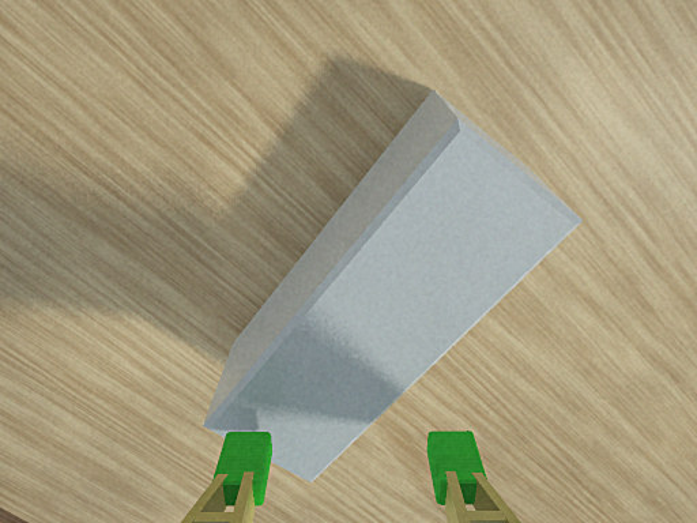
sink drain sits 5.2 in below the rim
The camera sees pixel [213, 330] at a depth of 6.2 in.
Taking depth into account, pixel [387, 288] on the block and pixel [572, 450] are 4.6 in apart.
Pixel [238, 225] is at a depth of 5.6 in.
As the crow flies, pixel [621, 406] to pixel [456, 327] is 3.7 in.
